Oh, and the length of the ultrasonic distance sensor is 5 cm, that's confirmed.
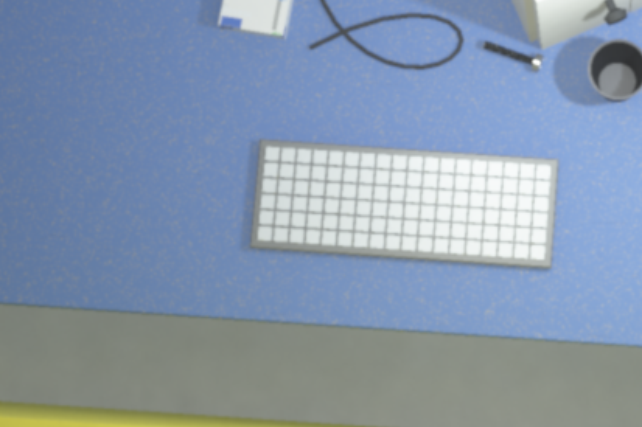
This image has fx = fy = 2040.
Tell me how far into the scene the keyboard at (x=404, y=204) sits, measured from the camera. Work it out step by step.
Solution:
True size ≈ 35.6 cm
Edges: (255, 193), (554, 213)
Size in pixels = √((554 - 255)² + (213 - 193)²) = 300 px
Distance from the camera = focal length · true size / size in pixels = 2040 · 35.6 / 300 = 242.1 cm
